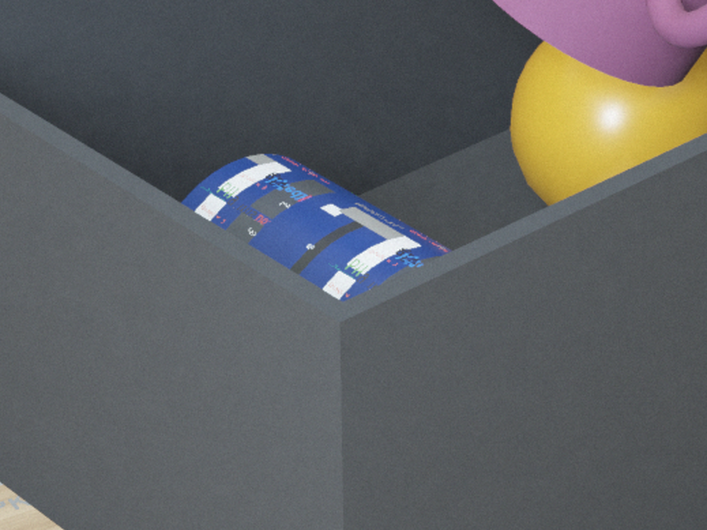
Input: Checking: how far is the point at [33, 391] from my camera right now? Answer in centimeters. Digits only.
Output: 81.7
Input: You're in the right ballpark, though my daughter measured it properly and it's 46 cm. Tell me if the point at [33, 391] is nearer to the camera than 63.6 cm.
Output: yes
